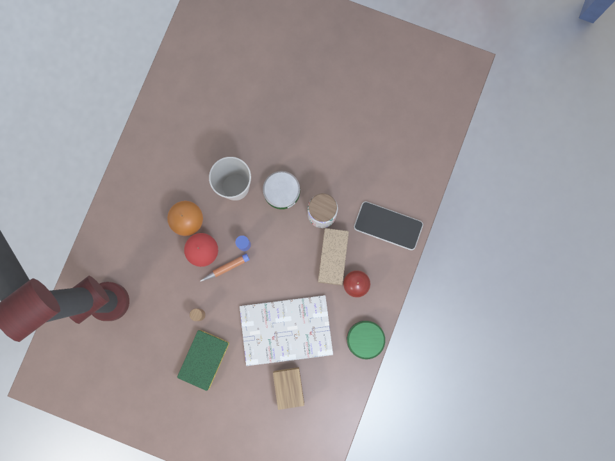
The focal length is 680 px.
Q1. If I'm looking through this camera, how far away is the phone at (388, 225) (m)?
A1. The depth is 1.57 meters.

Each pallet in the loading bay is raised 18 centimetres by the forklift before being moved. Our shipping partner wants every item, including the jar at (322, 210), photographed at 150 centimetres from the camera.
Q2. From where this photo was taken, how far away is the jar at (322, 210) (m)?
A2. About 1.47 meters from the camera.

